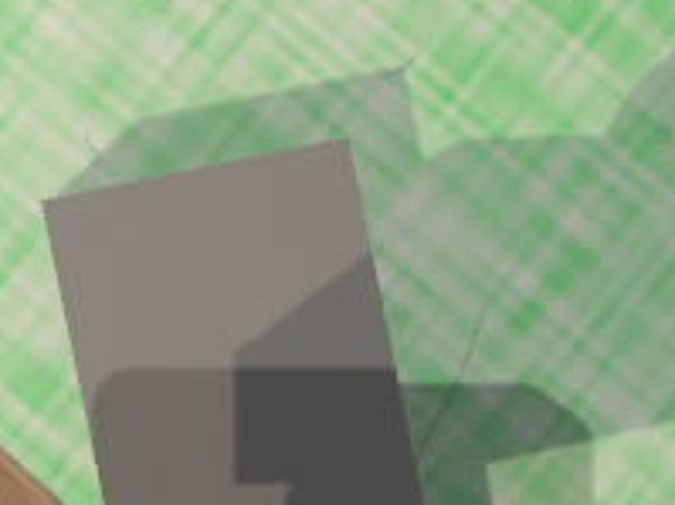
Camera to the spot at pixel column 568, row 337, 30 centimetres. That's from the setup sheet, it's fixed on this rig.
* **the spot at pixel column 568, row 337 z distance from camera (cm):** 30
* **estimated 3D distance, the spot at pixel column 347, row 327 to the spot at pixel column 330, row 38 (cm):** 8
